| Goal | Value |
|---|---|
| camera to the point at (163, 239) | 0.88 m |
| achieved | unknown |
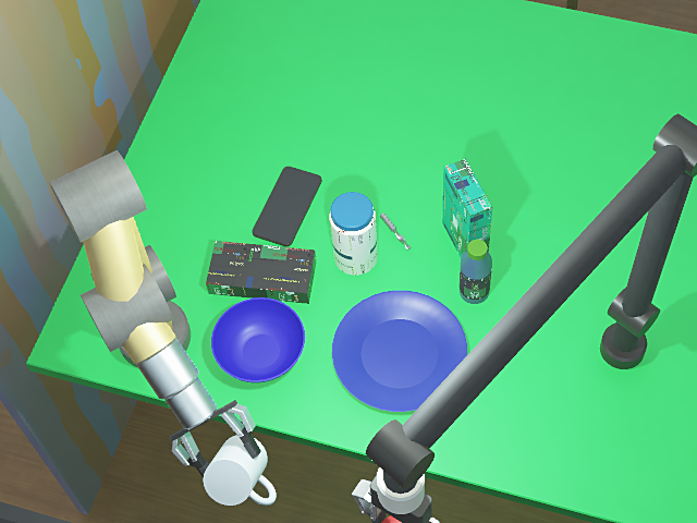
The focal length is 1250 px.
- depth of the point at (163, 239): 2.11 m
